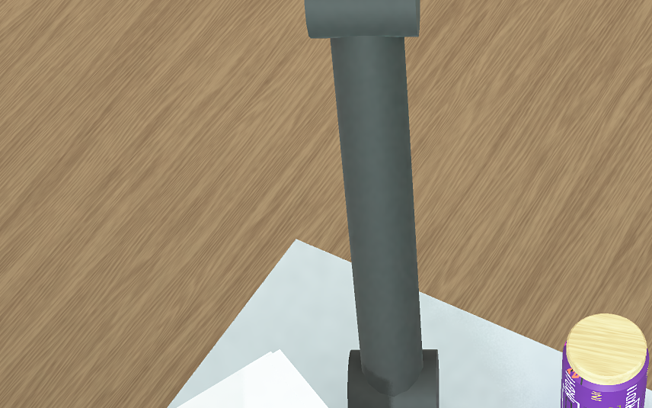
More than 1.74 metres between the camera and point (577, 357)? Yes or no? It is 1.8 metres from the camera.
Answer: Yes.
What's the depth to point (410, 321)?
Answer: About 1.72 metres.
